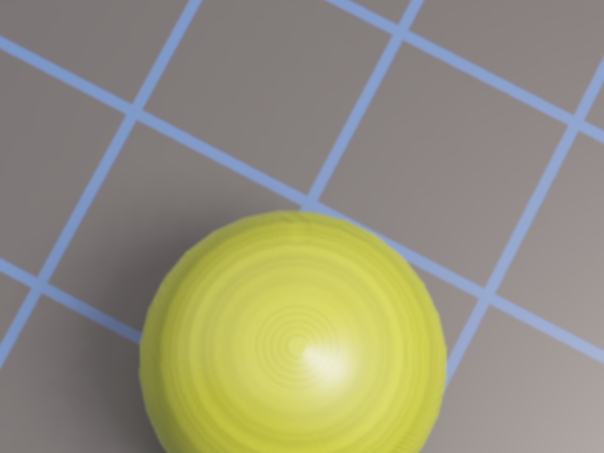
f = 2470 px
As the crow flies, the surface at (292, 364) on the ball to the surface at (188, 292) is 1.3 inches.
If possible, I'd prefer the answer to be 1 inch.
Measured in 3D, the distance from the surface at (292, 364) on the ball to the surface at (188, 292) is 1.3 inches.
